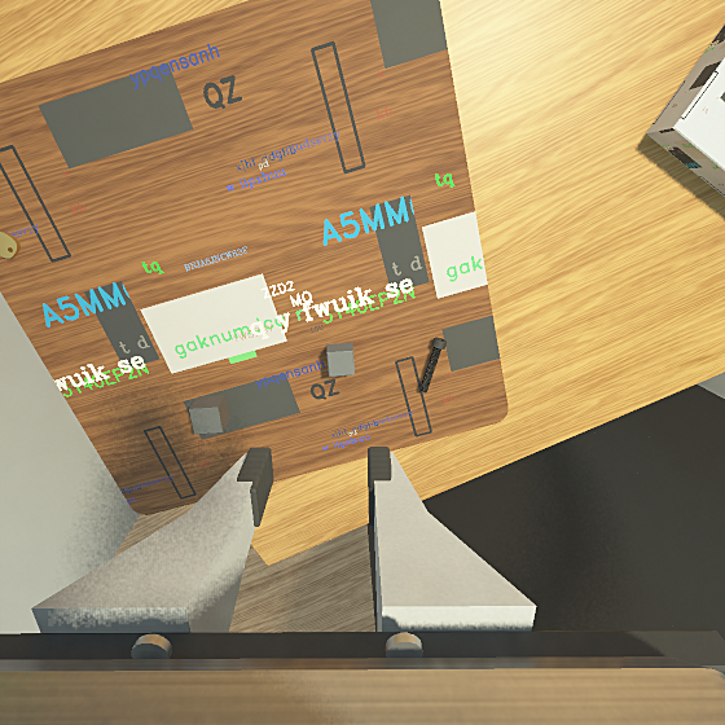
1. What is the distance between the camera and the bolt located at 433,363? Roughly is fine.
15 inches
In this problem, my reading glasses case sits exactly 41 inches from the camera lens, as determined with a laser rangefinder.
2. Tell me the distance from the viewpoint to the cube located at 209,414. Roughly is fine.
15 inches
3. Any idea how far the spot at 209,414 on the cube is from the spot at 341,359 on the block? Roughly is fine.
5 inches
